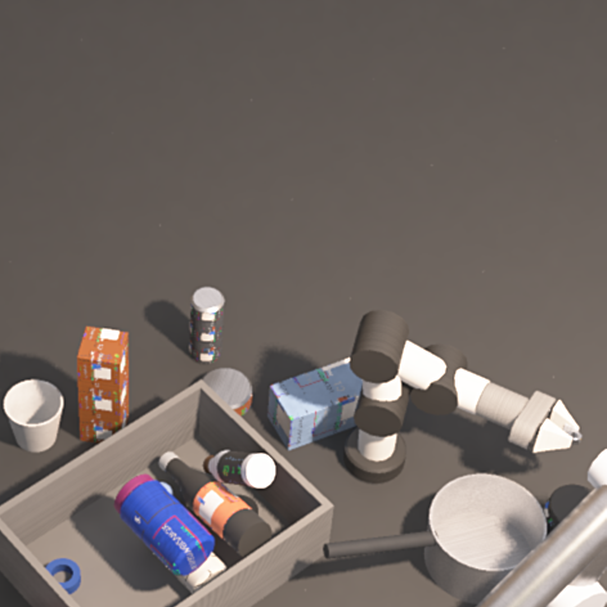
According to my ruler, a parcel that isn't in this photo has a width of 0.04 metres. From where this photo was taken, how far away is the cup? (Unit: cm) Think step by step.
True size ≈ 8.0 cm
Opposite edges: (8, 416), (59, 416)
Size in the image = 59 - 8 = 51 px
Focal length ≈ 1870 px
Distance = focal length * true size / size in the image = 1870 * 8.0 / 51 = 293.3 cm
